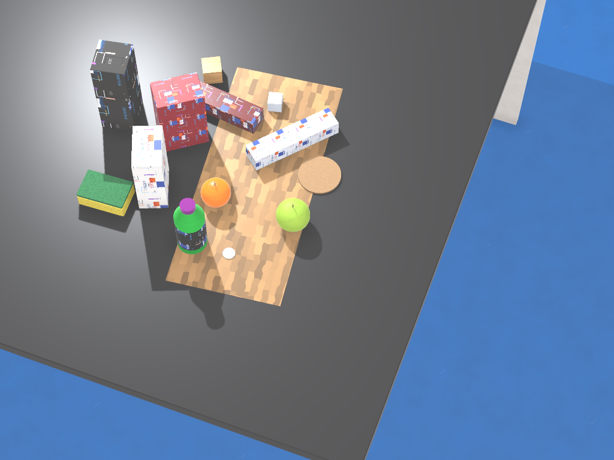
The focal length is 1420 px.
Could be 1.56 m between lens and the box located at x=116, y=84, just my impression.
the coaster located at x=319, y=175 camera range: 2.89 m.
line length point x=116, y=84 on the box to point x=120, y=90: 0.02 m.
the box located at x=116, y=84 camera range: 2.8 m.
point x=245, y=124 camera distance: 2.92 m.
